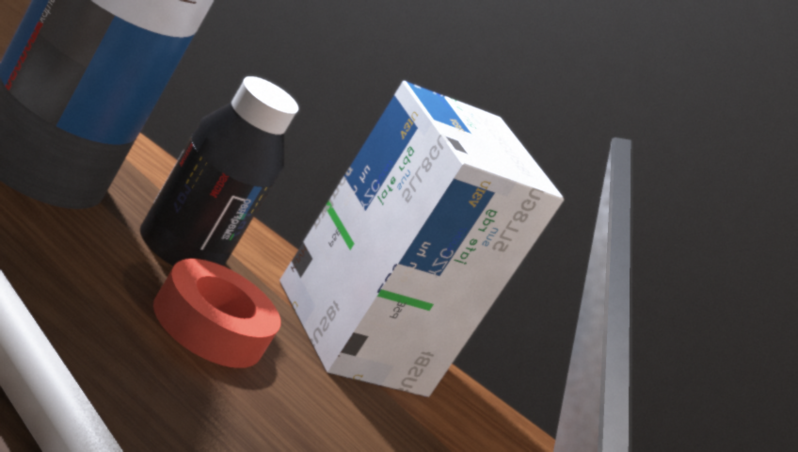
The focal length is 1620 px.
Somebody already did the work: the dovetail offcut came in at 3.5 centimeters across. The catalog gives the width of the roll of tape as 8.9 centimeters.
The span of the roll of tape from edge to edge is 8.9 centimeters.
